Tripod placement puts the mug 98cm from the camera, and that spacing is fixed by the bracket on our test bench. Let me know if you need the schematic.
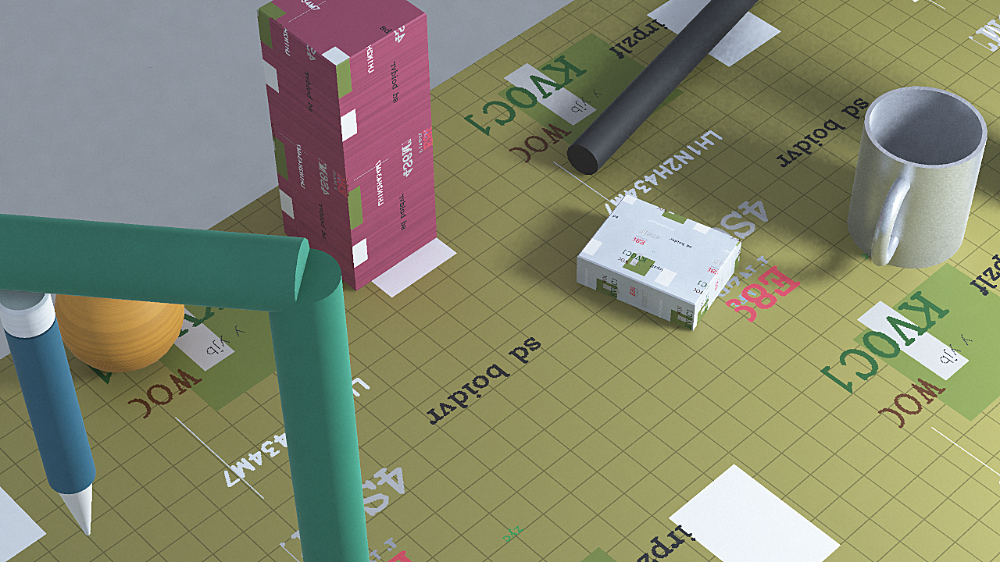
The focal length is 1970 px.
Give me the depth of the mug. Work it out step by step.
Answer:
Distance from the camera = 98.0 cm (your figure)
No estimate is needed, so the answer is 98.0 cm.
